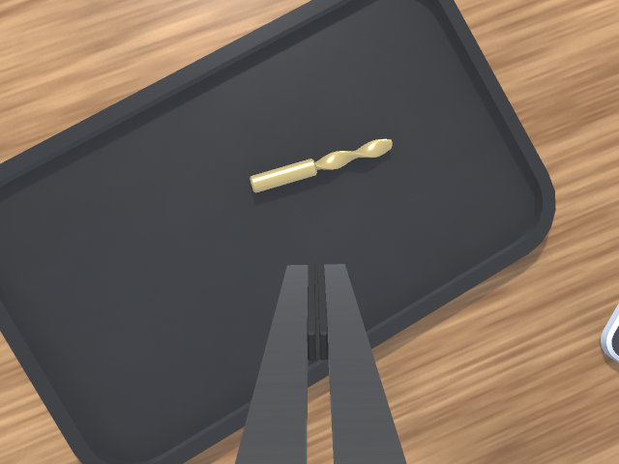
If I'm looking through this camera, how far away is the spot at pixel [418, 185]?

~28.4cm

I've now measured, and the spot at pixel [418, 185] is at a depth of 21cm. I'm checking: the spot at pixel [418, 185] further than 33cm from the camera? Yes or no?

no

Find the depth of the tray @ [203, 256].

~20.1cm

